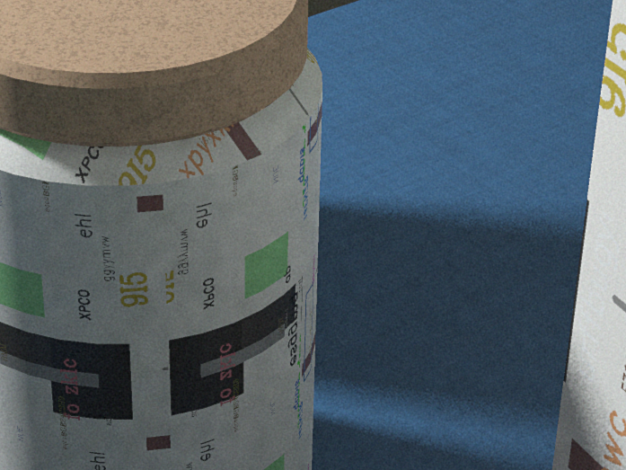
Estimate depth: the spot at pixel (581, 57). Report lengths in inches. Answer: 23.5
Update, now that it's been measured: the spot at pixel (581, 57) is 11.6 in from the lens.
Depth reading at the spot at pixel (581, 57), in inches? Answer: 11.6
